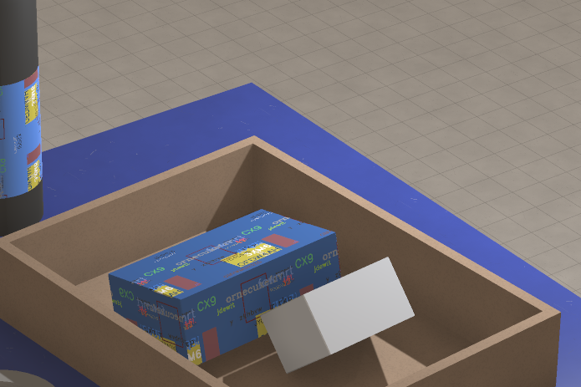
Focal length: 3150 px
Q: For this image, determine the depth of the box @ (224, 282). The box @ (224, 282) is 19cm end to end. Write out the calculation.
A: True size ≈ 19.0 cm (your figure)
Opposite edges: (137, 325), (336, 241)
Size in pixels = √((336 − 137)² + (325 − 241)²) = 216 px
Distance = focal length × true size / size in pixels = 3150 × 19.0 / 216 = 277.1 cm
